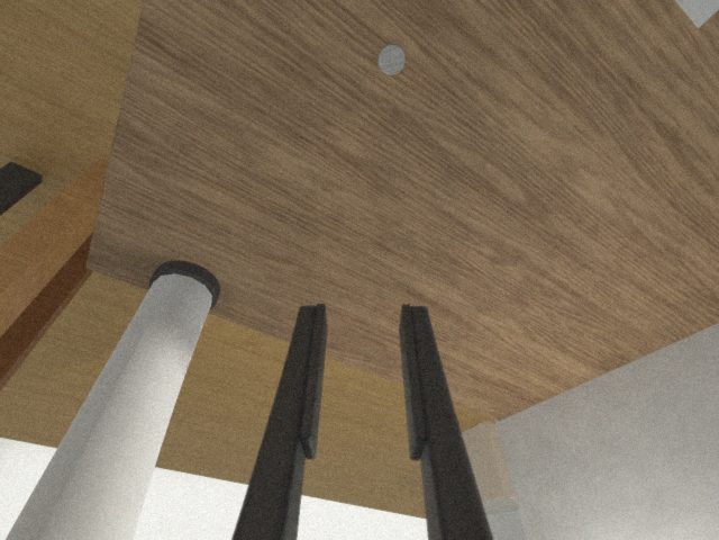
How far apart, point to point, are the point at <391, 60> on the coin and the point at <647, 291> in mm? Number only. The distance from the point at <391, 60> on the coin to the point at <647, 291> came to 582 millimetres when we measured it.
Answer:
582
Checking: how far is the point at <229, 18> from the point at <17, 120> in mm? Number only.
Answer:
1684
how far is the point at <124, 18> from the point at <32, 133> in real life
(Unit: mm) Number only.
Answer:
678
